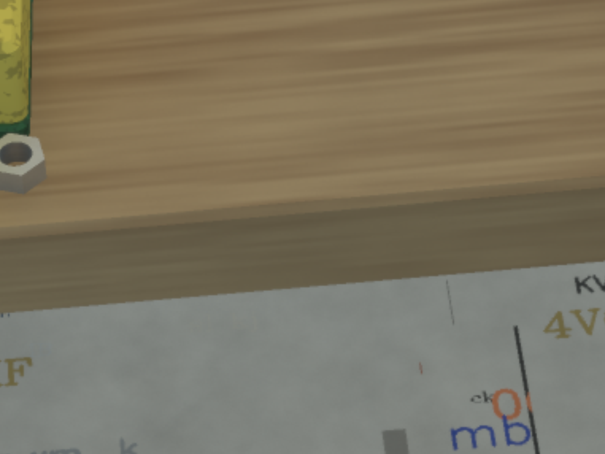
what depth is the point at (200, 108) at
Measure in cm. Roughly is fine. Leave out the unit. 98
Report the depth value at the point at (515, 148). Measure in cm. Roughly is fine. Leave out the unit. 97
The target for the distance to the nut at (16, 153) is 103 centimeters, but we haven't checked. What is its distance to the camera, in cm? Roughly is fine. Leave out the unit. 96
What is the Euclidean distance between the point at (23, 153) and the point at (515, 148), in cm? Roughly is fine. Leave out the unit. 12
